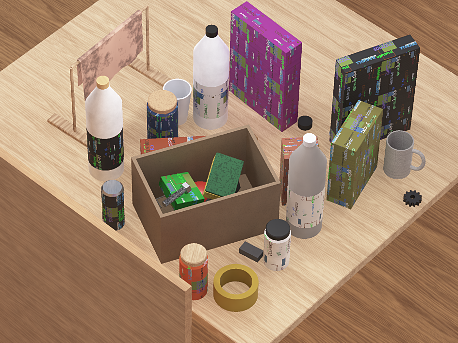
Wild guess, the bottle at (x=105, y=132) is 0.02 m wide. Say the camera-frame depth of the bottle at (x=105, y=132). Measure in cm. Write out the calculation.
Real size: about 8.6 cm
Edge pixels: (86, 129), (122, 127)
Size in the image = sqrt((122 - 86)^2 + (129 - 127)^2) = 36 px
Focal length: about 2080 px
Depth = focal length * real size / size in the image = 2080 * 8.6 / 36 = 496.9 cm
